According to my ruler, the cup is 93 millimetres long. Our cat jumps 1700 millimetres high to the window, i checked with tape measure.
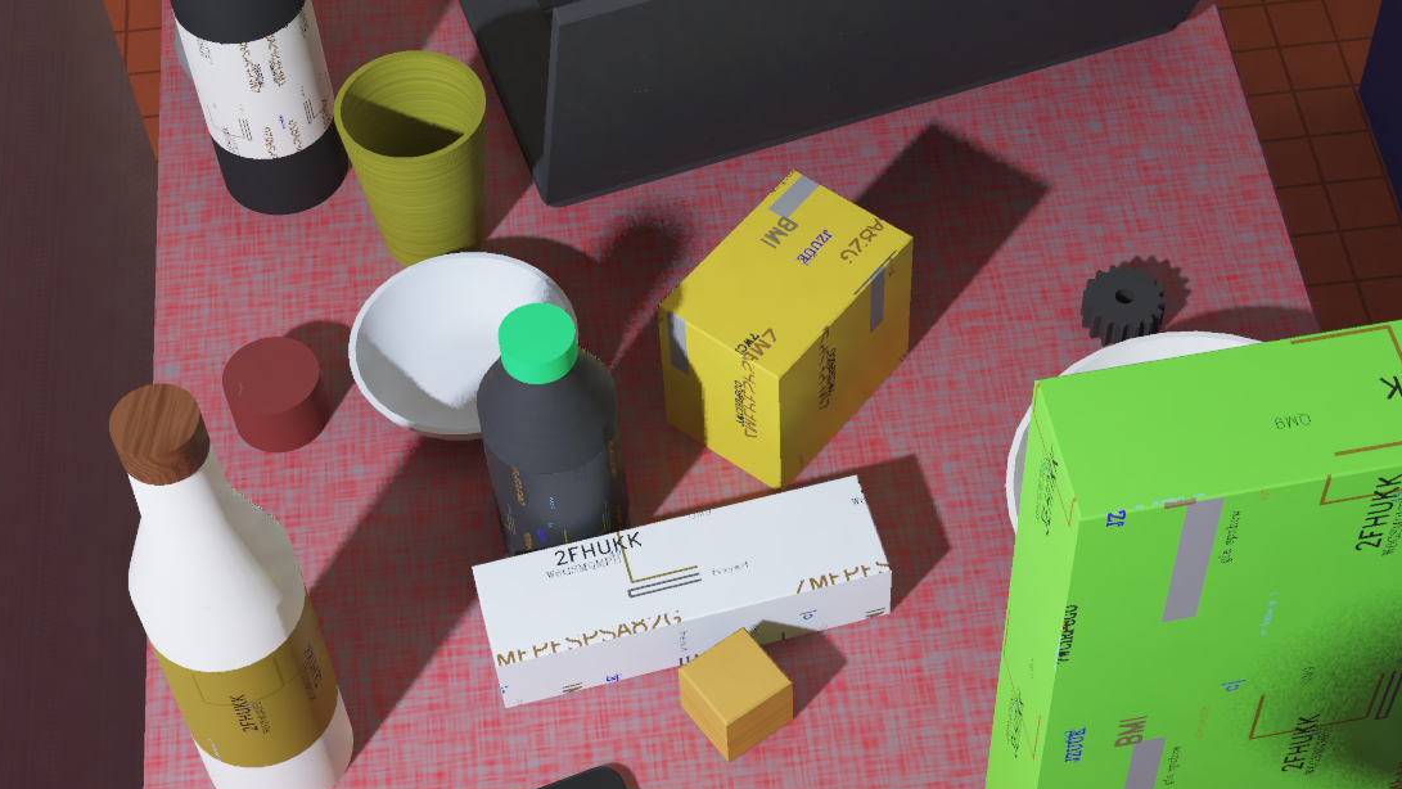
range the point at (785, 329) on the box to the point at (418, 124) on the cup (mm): 231
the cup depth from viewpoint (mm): 1139
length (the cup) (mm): 93
